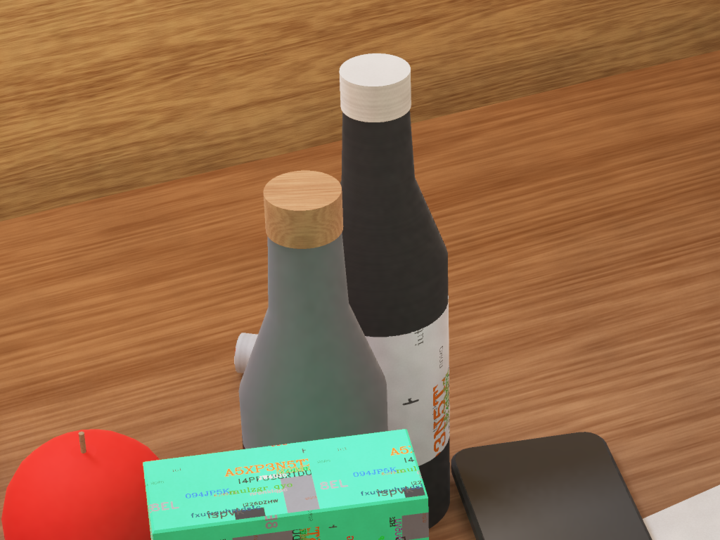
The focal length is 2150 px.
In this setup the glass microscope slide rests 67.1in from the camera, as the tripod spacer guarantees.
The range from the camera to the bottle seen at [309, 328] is 32.9in.
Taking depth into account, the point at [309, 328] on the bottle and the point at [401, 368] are 4.9in apart.
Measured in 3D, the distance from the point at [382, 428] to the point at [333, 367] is 1.7in.
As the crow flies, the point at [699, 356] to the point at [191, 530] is 18.4in.
